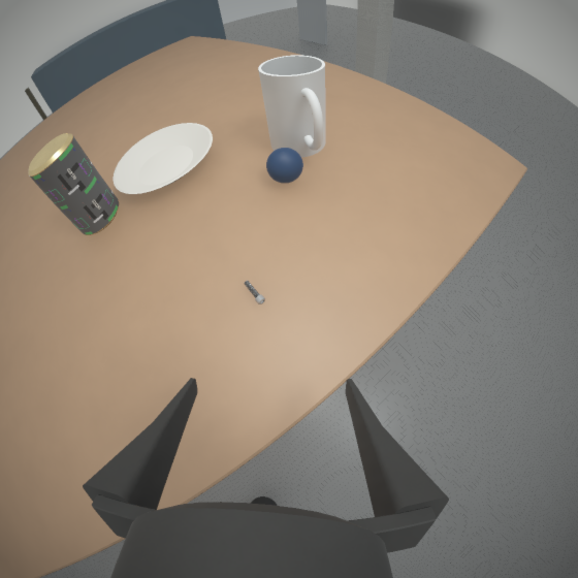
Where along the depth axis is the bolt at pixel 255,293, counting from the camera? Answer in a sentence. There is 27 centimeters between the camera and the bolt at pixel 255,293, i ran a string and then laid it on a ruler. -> The bolt at pixel 255,293 is at a depth of 27 centimeters.
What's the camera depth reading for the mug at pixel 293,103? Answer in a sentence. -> The mug at pixel 293,103 has a depth from the camera of 28.4 centimeters.
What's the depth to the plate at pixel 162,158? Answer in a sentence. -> The distance from the camera to the plate at pixel 162,158 is 38.7 centimeters.
